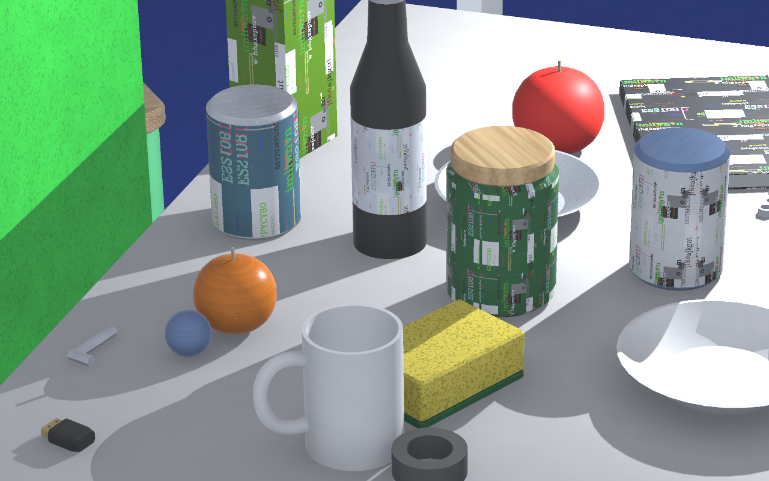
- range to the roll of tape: 159 cm
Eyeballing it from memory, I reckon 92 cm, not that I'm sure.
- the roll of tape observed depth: 159 cm
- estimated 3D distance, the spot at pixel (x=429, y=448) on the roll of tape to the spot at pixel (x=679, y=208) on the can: 31 cm
